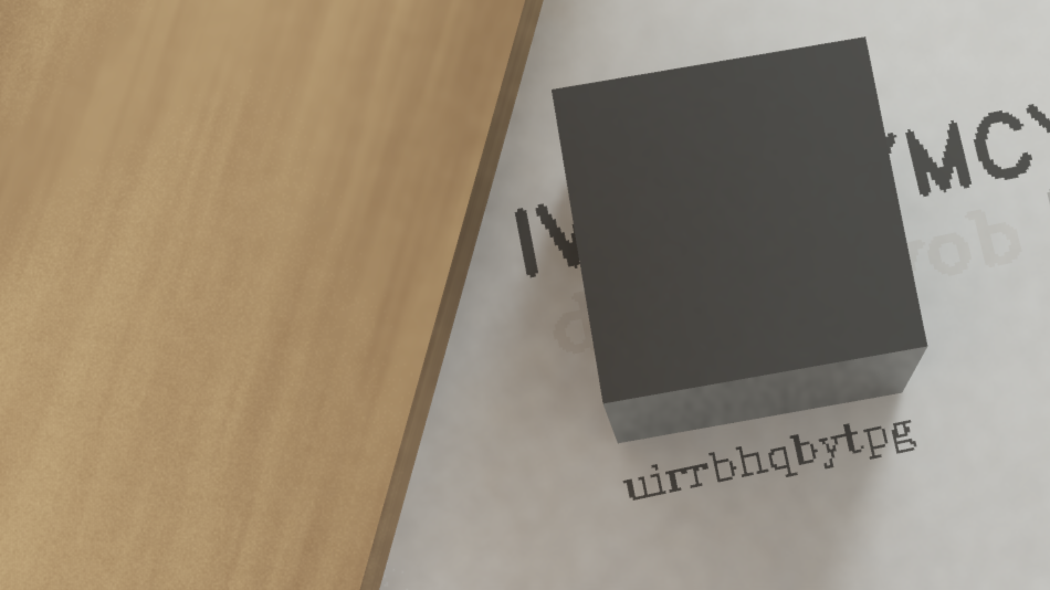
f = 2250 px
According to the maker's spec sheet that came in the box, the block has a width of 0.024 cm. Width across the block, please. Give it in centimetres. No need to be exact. I think there's been a mix-up: it looks like 4 cm, not 0.024 cm.
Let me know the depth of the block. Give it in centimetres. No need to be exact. 25 cm
